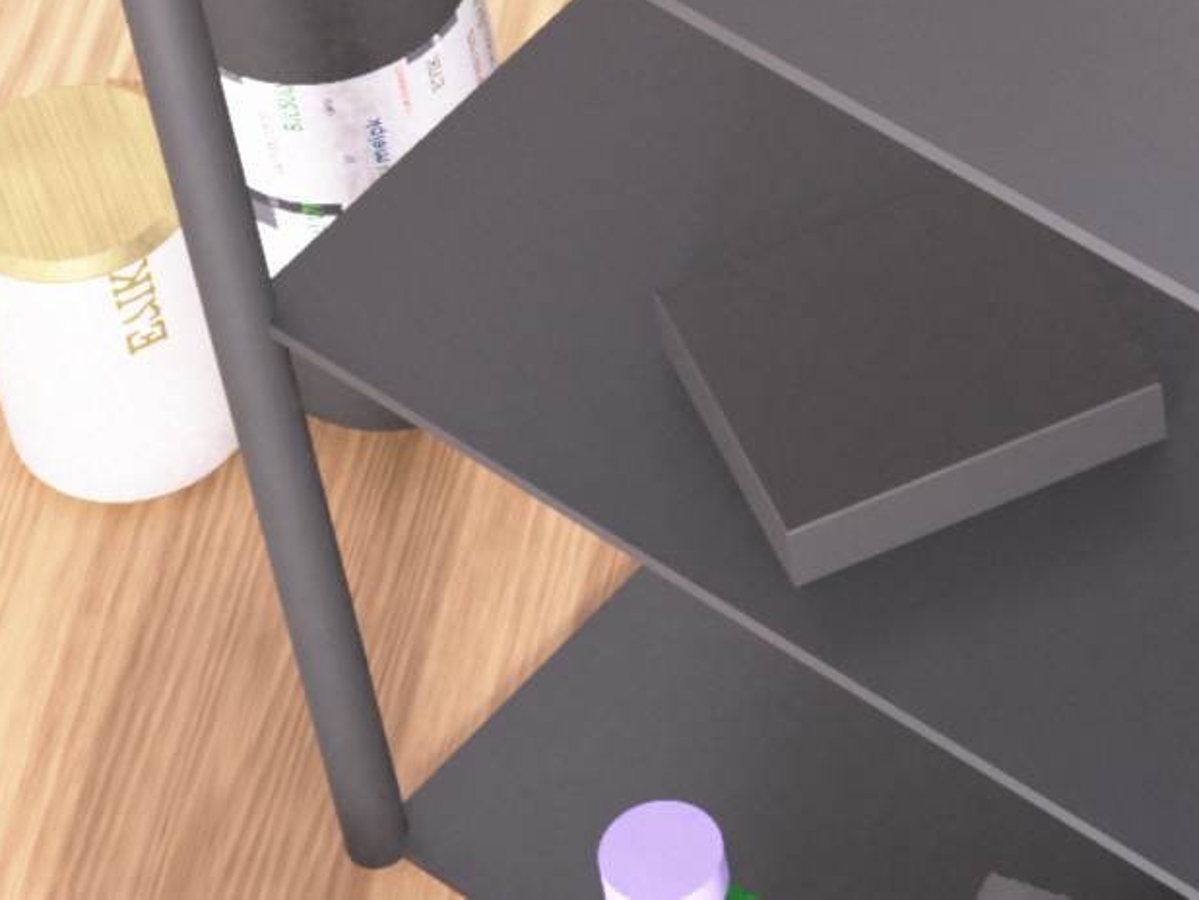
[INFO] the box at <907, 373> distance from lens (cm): 165
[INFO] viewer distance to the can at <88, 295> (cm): 188
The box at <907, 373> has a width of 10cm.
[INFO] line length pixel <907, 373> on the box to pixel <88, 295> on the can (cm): 33
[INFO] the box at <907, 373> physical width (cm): 10
